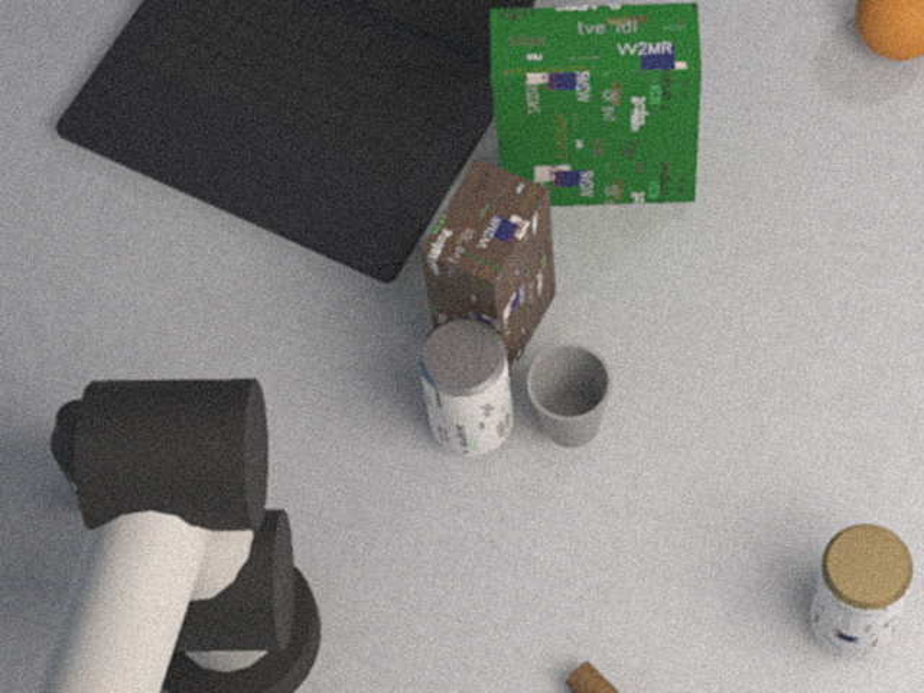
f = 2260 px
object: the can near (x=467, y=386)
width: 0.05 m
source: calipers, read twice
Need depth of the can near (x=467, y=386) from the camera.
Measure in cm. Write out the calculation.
True size = 5.0 cm, as given
Opposite edges: (425, 392), (508, 382)
Size in the image = sqrt((508 - 425)**2 + (392 - 382)**2) = 84 px
Depth = focal length * true size / size in the image = 2260 * 5.0 / 84 = 134.5 cm
